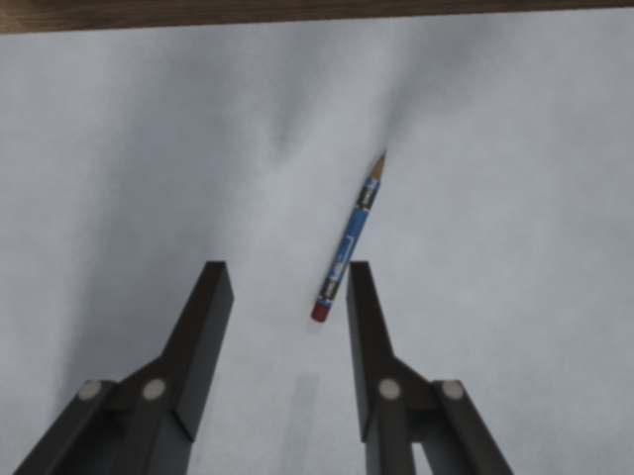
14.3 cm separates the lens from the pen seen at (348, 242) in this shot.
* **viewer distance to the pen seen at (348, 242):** 14.3 cm
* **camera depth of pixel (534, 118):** 15.2 cm
